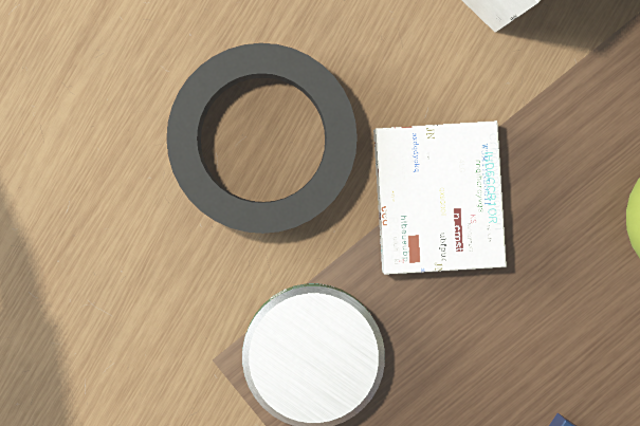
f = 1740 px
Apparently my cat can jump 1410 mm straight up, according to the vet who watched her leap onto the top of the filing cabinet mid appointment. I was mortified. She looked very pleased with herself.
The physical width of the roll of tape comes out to 111 mm.
